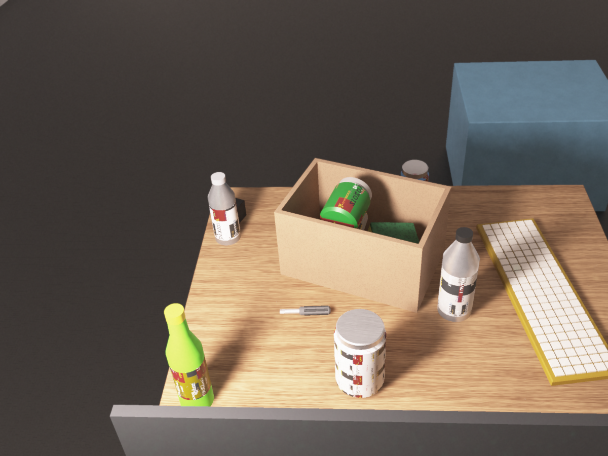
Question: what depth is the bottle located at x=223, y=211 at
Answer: Approximately 57 in.

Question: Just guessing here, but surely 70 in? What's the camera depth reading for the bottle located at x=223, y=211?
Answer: It's about 57 in away.

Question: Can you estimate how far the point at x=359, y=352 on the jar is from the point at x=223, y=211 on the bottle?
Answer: Close to 20 in.

